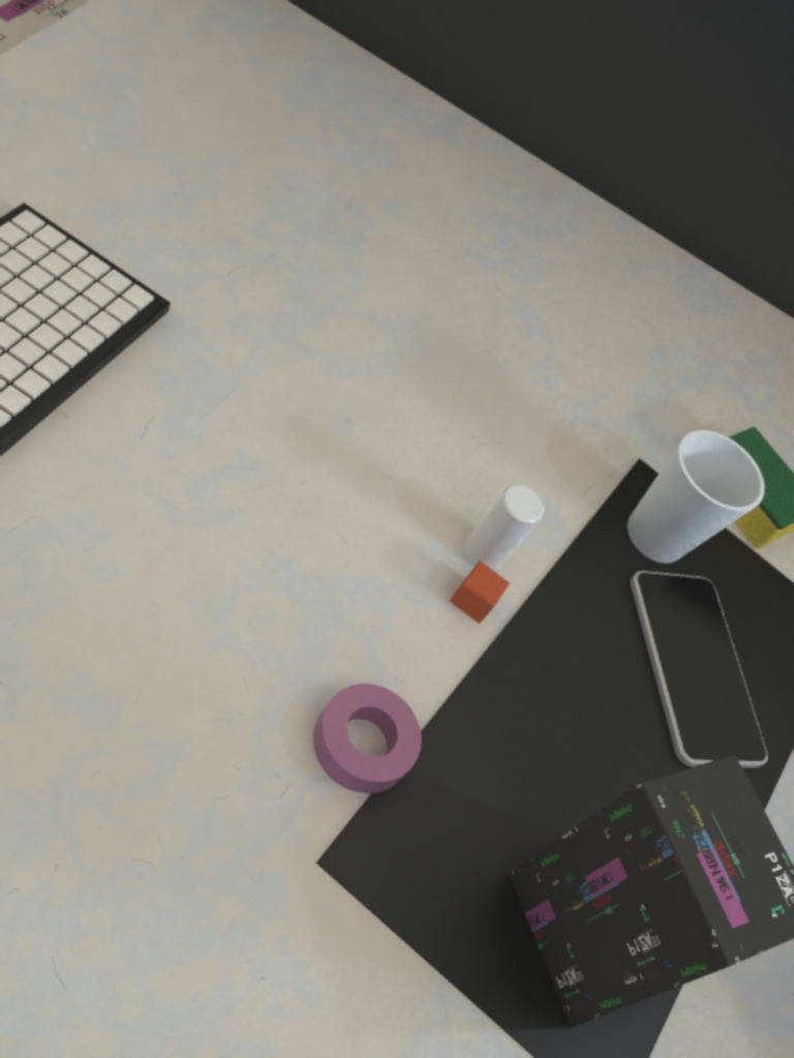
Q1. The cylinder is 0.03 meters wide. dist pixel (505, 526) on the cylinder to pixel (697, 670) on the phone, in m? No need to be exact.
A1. 0.19 meters

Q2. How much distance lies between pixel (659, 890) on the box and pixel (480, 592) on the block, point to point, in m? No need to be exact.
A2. 0.26 meters

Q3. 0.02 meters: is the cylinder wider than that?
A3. yes

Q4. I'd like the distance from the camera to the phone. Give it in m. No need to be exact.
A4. 0.81 meters

